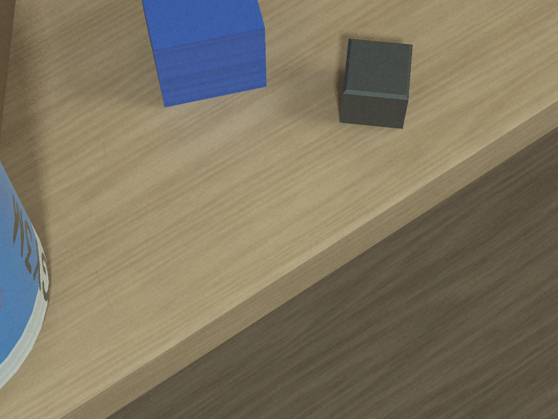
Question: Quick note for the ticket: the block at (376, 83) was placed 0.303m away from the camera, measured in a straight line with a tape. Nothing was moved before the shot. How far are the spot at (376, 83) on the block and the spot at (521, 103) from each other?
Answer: 0.047m

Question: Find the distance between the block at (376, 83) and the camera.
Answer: 0.303m

